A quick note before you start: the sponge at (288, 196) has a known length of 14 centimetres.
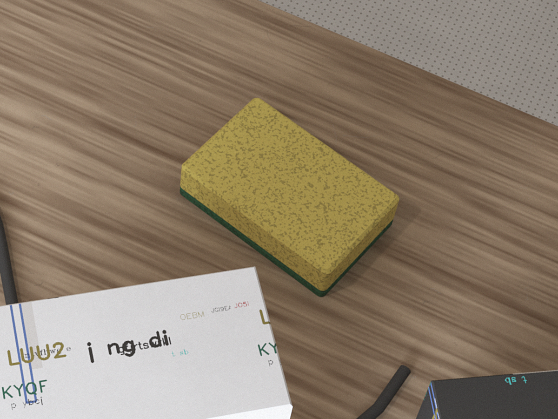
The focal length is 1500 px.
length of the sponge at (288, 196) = 14 centimetres
